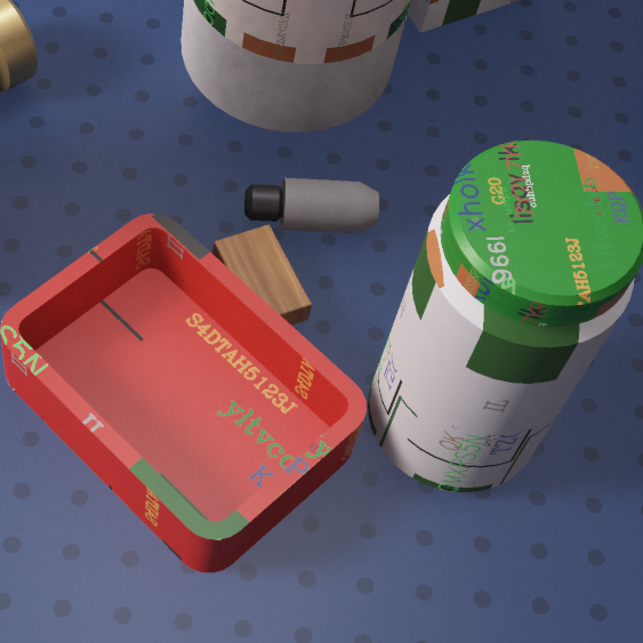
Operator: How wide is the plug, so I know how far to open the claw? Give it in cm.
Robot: It measures about 1.9cm.
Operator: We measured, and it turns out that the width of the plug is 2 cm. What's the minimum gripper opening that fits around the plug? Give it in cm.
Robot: 2cm
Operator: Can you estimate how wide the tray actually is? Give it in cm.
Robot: 12.1cm
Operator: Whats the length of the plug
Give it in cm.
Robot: 5.4cm.
